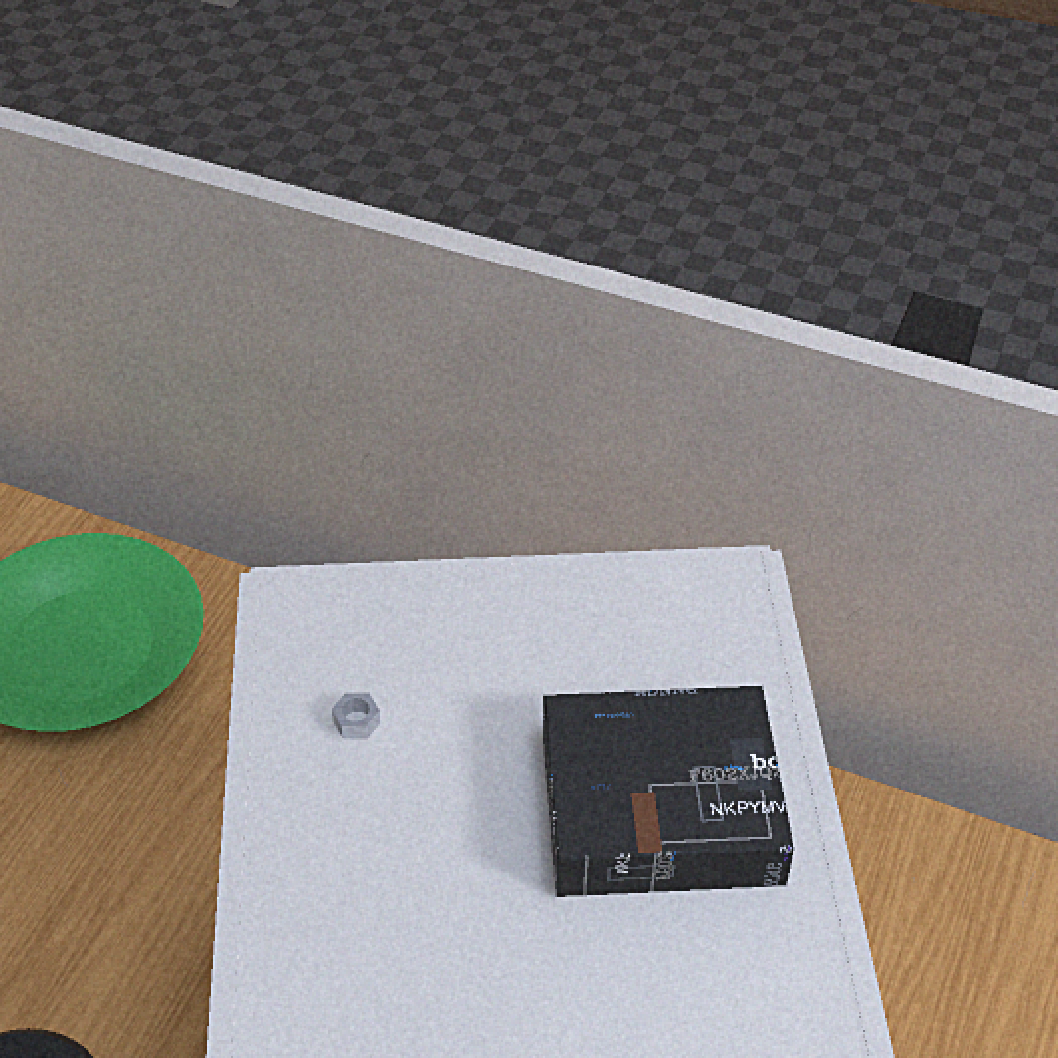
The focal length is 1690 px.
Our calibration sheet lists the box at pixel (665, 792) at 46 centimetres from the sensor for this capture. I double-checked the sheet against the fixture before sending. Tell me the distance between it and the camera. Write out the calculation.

Depth = 46.0 cm (from the question)
So the depth is 46.0 cm.
